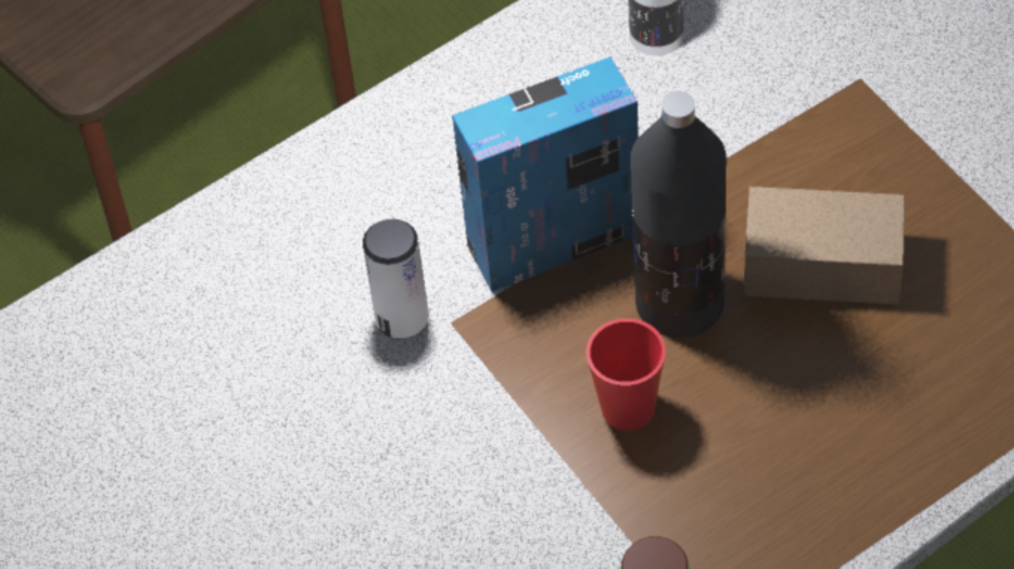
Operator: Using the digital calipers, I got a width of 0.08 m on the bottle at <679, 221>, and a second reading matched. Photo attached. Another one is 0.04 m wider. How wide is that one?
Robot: 0.12 m
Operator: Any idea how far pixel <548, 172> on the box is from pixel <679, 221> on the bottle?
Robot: 0.14 m
